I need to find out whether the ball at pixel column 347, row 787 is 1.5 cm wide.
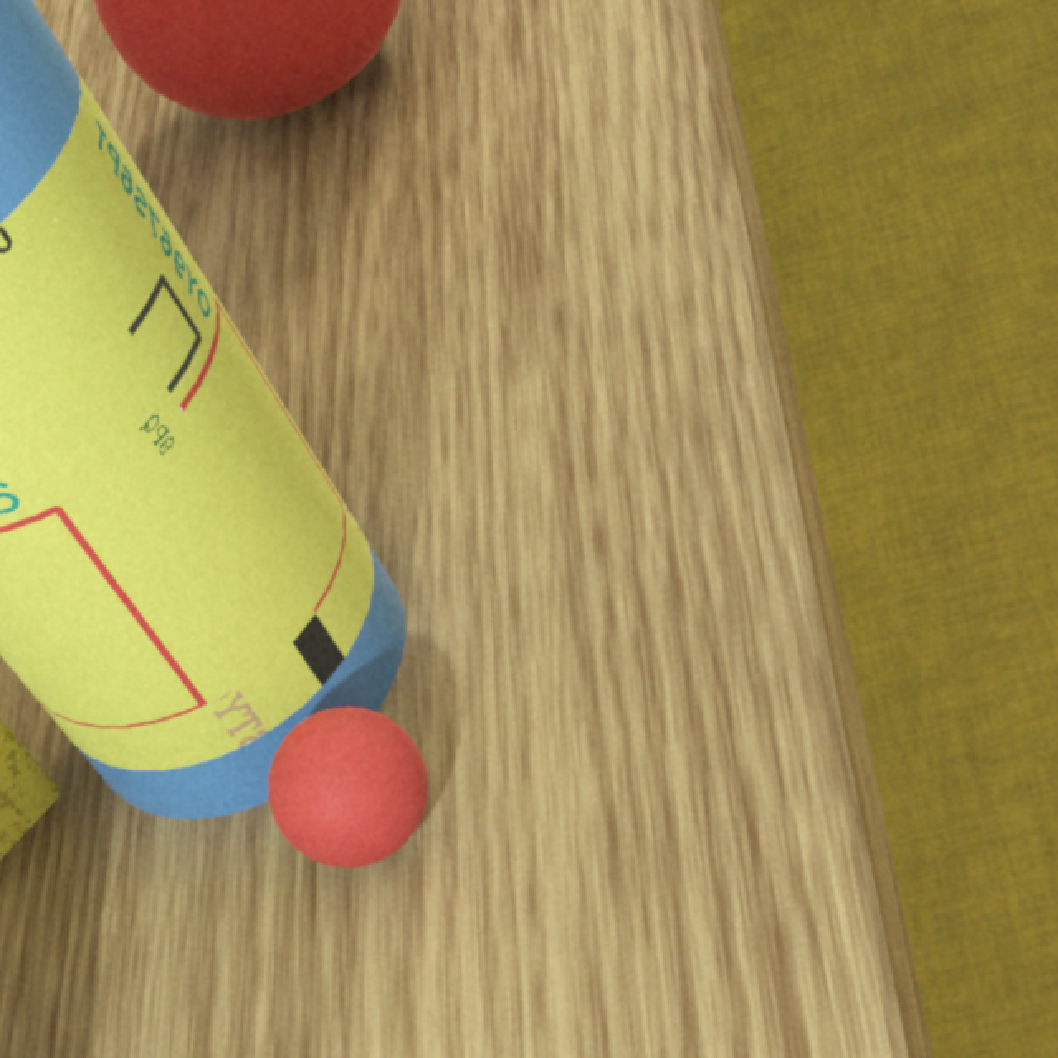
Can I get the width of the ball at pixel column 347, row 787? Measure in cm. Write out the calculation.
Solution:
Distance from the camera ≈ 36.4 cm
Edge pixels: (268, 787), (427, 787)
Apparent span = 427 − 268 = 159 px
Focal length ≈ 2220 px
True span = distance from the camera × apparent span / focal length = 36.4 × 159 / 2220 = 2.6 cm
